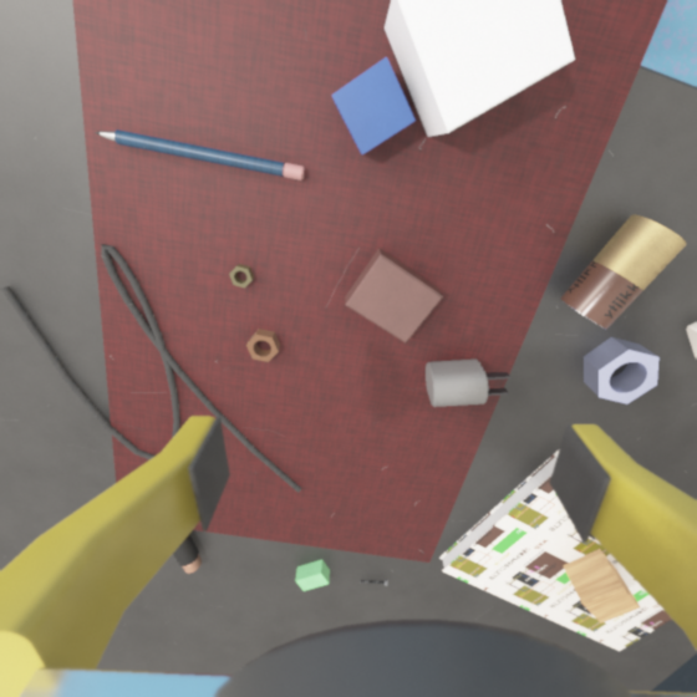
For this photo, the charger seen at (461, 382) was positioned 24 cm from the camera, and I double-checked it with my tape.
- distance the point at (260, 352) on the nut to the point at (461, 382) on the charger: 13 cm
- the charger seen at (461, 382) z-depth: 24 cm
